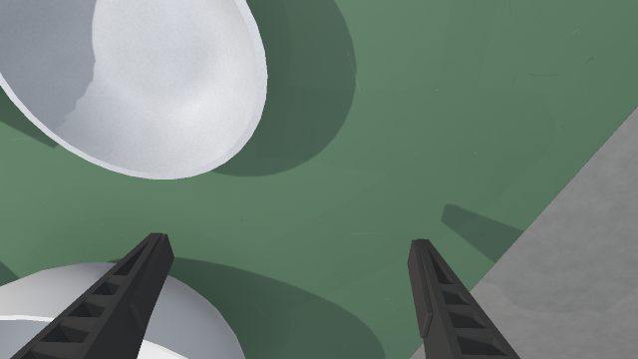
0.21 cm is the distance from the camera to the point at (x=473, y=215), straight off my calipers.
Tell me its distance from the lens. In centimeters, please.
I think there's been a mix-up: it looks like 19.9 cm, not 0.21 cm.
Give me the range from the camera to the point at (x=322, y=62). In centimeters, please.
I'd say 15.7 cm.
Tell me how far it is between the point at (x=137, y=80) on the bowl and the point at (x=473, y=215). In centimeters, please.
Approximately 16.1 cm.
